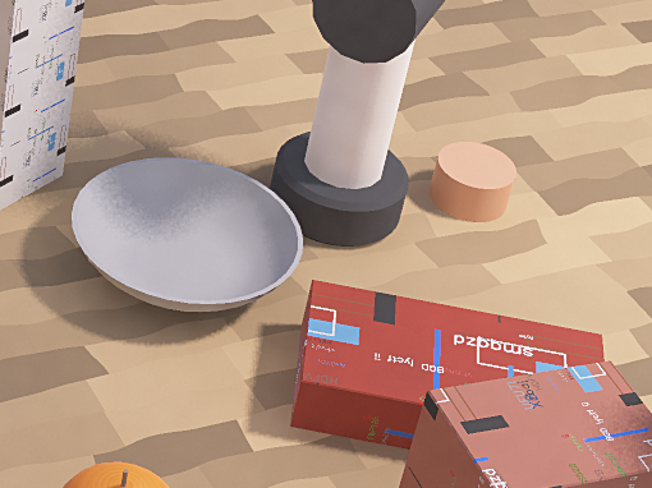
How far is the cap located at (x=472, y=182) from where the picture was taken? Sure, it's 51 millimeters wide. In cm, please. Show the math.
True size ~ 5.1 cm (as stated)
Edges: (435, 170), (511, 193)
Apparent size = sqrt((511 - 435)**2 + (193 - 170)**2) = 79 px
Focal length ~ 1900 px
Distance = focal length * true size / apparent size = 1900 * 5.1 / 79 = 122.7 cm
